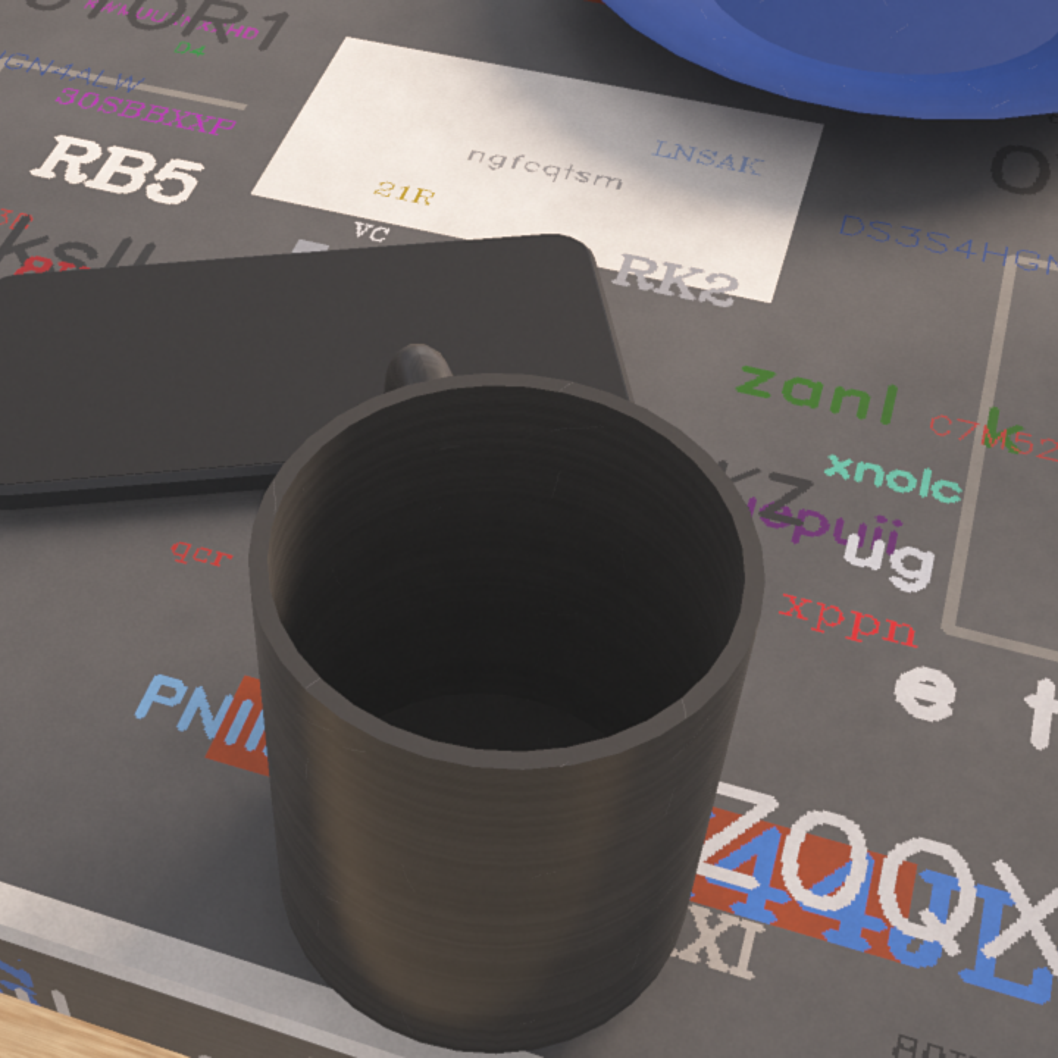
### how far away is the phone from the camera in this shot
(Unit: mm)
Measured from the camera, the phone is 428mm away.

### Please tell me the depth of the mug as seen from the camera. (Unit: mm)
The depth of the mug is 352mm.

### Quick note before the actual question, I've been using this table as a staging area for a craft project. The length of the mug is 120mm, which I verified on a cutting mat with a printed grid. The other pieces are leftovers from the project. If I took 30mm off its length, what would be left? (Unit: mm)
It works out to 90mm.

